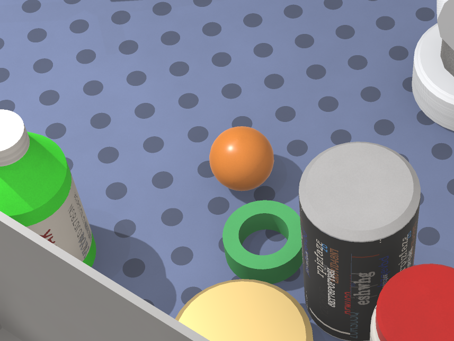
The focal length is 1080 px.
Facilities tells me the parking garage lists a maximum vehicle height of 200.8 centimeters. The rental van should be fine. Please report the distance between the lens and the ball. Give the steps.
Actual size ≈ 4.2 cm
Endpoints: (209, 158), (273, 158)
Apparent size = 273 - 209 = 64 px
Depth = focal length × actual size / apparent size = 1080 × 4.2 / 64 = 70.9 cm
